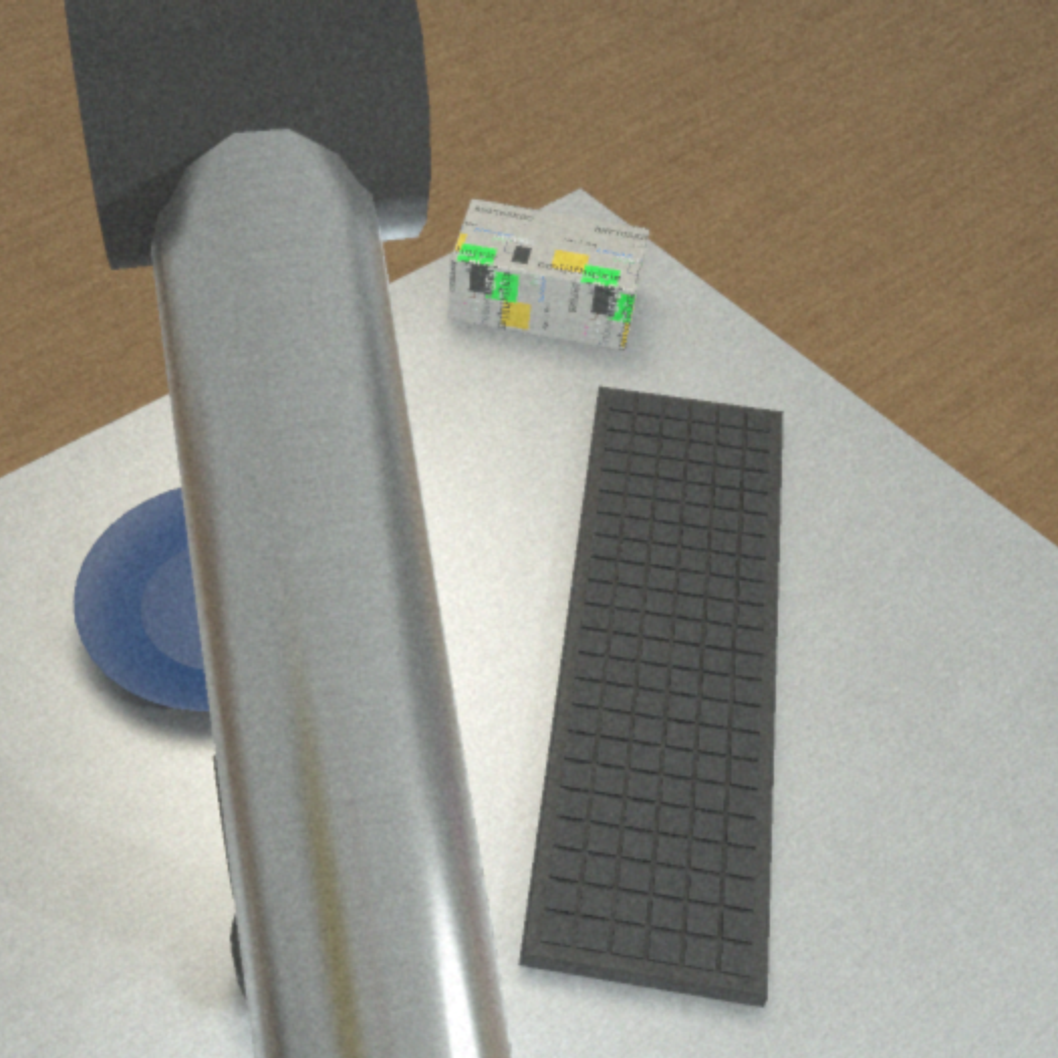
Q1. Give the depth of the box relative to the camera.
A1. Roughly 1012 mm.

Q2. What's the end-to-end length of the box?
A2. Roughly 135 mm.

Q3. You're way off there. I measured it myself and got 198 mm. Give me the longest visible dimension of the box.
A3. 198 mm.

